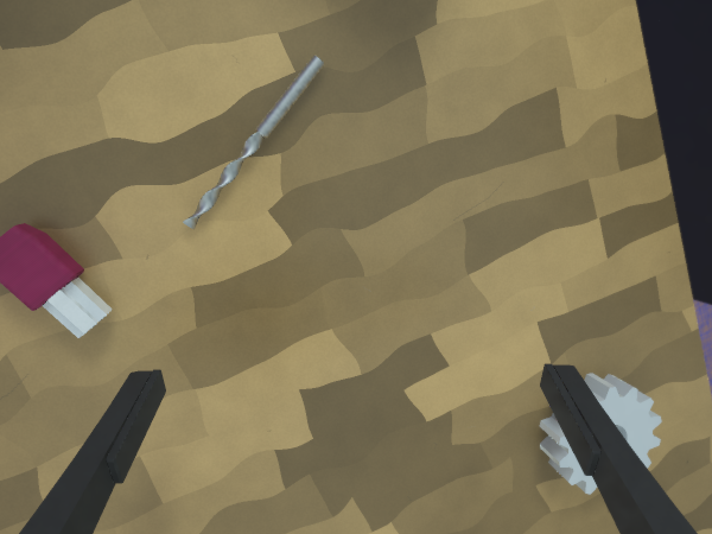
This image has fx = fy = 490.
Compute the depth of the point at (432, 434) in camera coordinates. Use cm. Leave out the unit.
20
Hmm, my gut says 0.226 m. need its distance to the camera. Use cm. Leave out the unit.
20
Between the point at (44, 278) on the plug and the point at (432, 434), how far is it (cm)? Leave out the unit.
15.1
